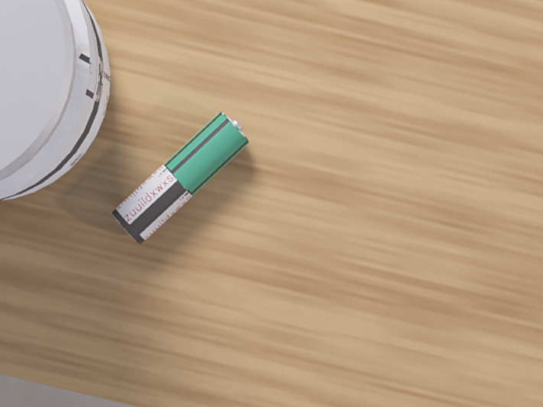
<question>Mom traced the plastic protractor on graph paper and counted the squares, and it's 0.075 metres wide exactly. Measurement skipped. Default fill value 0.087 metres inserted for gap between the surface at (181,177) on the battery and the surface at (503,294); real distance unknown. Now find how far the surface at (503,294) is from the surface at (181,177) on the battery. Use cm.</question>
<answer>11.6cm</answer>
